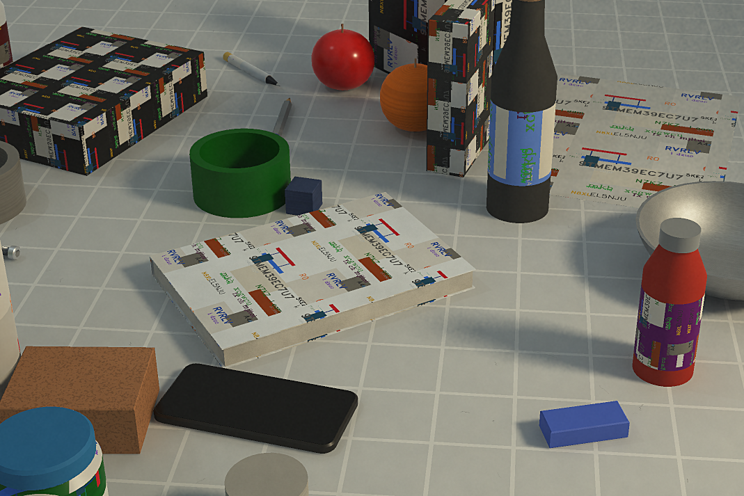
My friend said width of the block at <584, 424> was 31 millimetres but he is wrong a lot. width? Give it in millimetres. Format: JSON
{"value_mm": 28}
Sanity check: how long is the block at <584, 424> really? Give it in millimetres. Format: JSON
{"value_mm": 63}
